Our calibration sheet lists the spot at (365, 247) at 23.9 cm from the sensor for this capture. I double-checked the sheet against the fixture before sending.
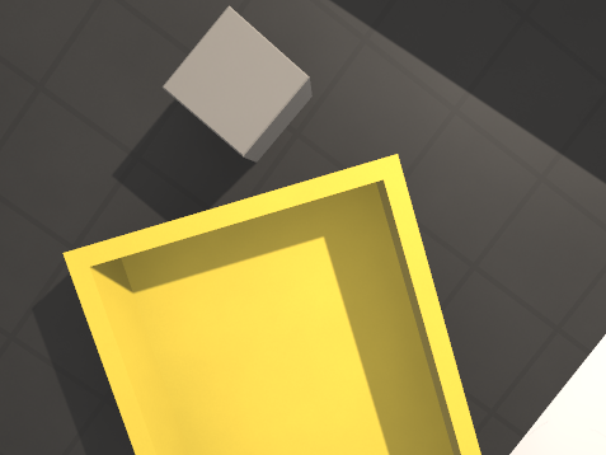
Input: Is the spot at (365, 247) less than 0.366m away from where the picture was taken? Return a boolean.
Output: True
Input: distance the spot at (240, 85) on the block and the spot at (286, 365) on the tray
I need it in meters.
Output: Approx. 0.134m.
